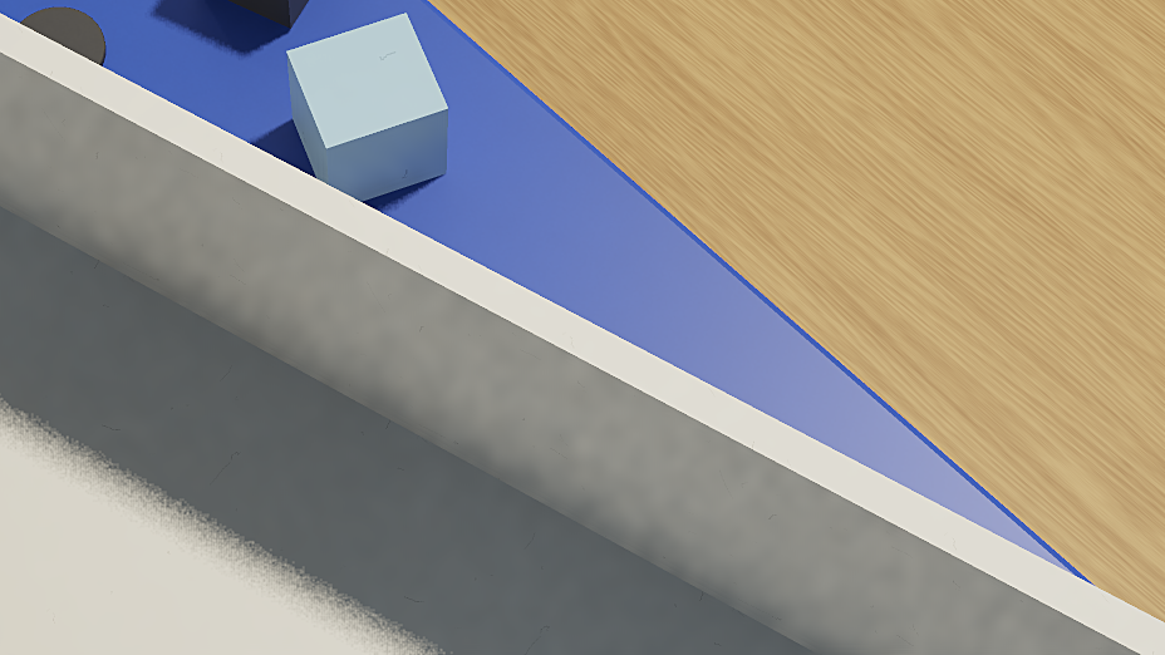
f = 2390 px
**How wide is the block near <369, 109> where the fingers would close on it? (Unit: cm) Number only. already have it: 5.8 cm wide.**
5.8

